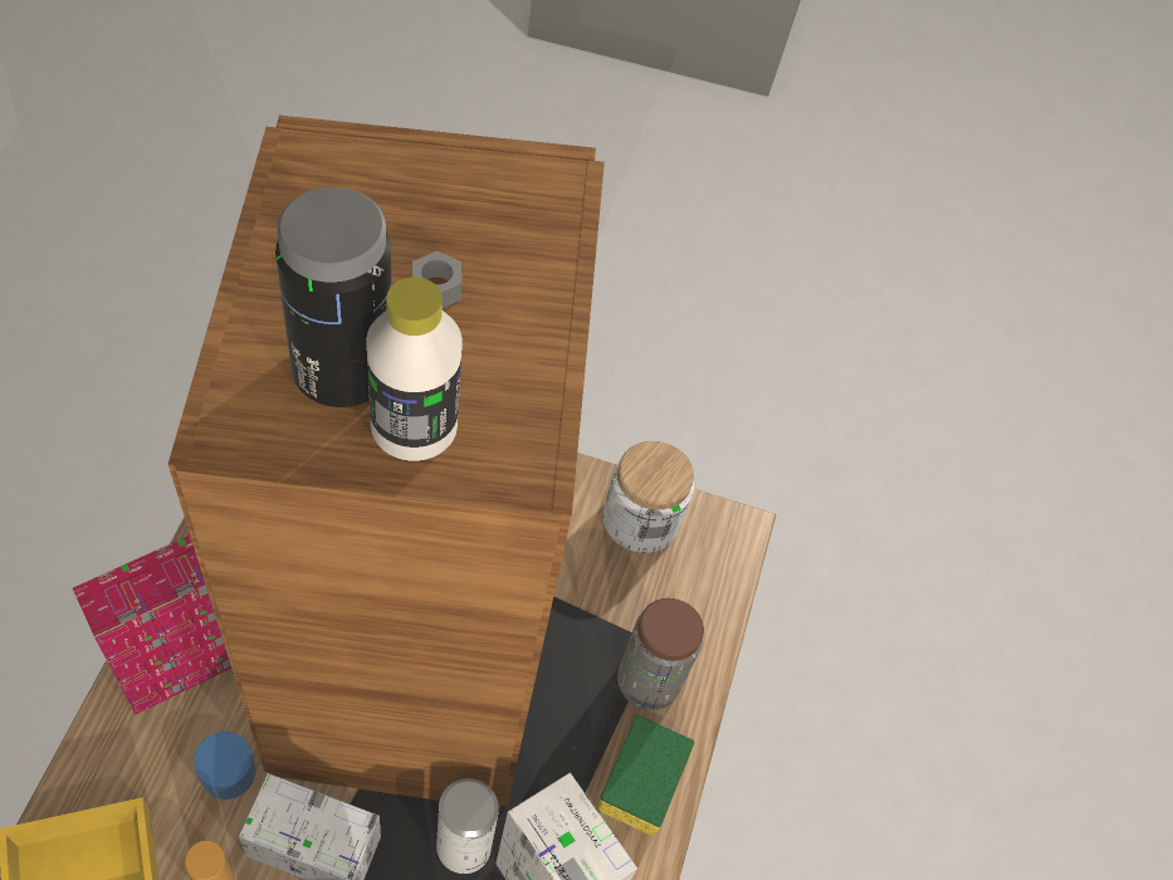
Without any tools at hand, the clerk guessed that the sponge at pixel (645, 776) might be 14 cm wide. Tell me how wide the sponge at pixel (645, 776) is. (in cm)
6.1 cm.
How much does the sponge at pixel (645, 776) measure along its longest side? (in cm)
10.2 cm.
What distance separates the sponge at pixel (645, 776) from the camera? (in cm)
121.3 cm.
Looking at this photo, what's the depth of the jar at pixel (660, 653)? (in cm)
117 cm.
